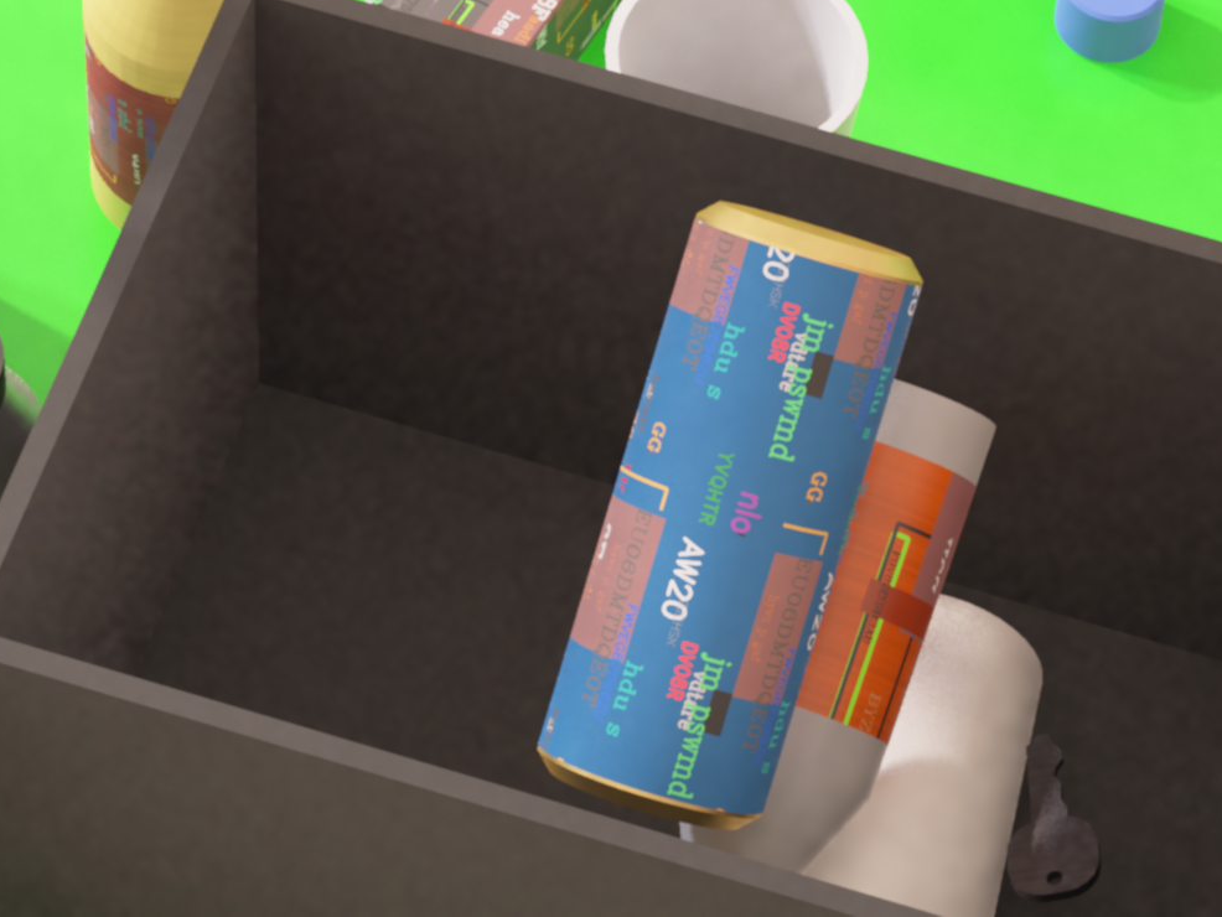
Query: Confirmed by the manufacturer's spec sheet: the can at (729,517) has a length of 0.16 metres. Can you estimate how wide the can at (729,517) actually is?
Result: 0.06 metres wide.
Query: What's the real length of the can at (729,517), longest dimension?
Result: From what you told me, 0.16 metres.
